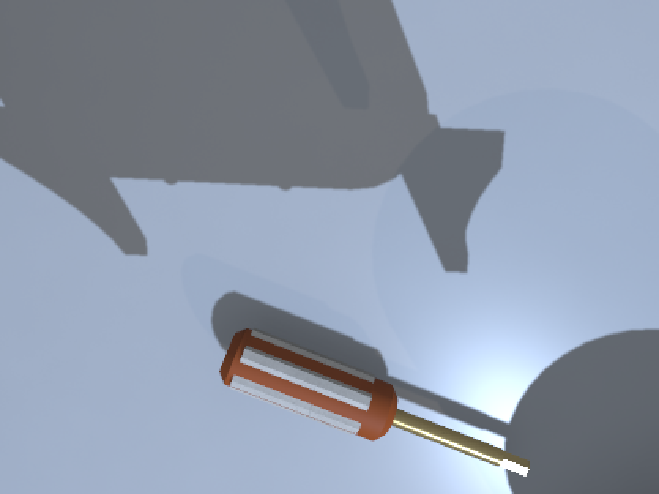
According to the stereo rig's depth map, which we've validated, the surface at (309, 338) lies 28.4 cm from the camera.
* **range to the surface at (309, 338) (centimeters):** 28.4
